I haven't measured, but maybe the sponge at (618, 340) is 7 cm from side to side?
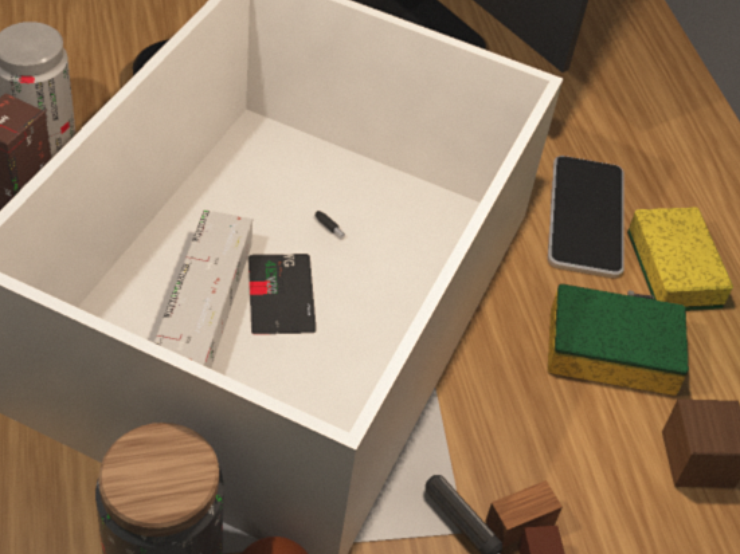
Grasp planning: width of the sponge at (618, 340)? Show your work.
Distance from the camera ≈ 99.2 cm
Edges: (612, 382), (627, 295)
Span in pixels = √((627 - 612)² + (382 - 295)²) = 88 px
Focal length ≈ 1190 px
Physical span = distance from the camera × span in pixels / focal length = 99.2 × 88 / 1190 = 7.3 cm
